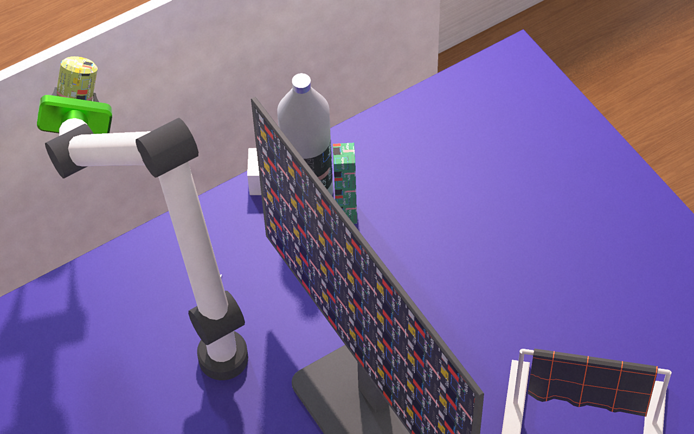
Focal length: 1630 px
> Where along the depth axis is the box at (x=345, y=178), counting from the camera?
2.79m.
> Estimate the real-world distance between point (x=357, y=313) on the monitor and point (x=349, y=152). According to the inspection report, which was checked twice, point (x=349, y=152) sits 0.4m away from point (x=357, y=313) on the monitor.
0.4m.
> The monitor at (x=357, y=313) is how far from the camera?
2.49m.
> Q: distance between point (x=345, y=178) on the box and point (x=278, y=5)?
0.53m.
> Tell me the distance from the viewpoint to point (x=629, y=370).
2.55m.
